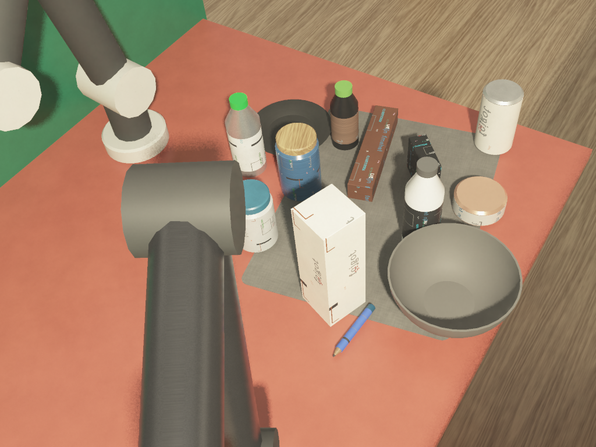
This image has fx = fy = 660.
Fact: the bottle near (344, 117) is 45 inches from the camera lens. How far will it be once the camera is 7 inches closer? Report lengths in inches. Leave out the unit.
38
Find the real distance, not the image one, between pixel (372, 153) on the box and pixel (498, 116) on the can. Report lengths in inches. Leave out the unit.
8.5
